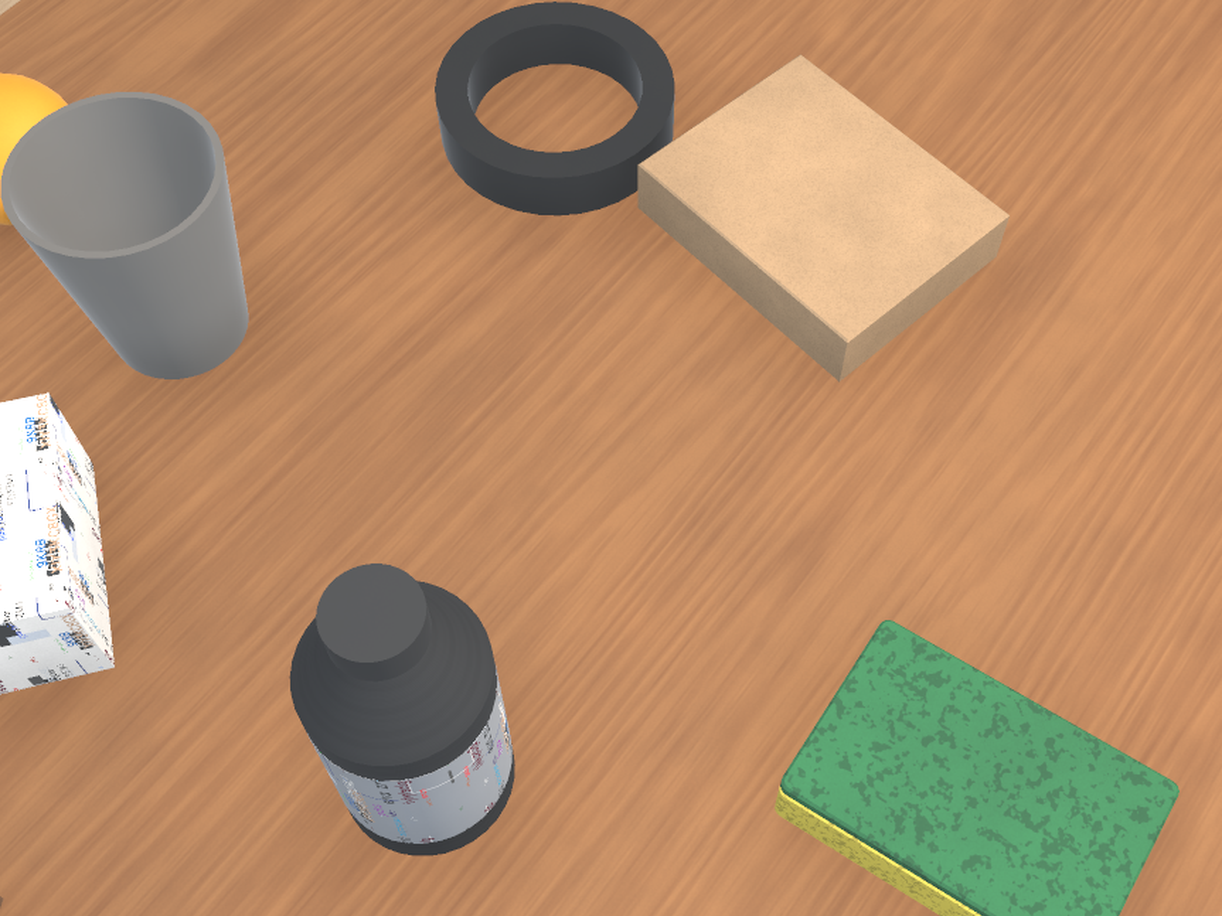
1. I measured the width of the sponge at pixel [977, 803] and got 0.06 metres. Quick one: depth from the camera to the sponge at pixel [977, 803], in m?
0.38
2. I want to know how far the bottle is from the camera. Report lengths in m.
0.326
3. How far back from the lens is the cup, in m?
0.453
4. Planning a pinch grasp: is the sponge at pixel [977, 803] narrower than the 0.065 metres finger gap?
Yes
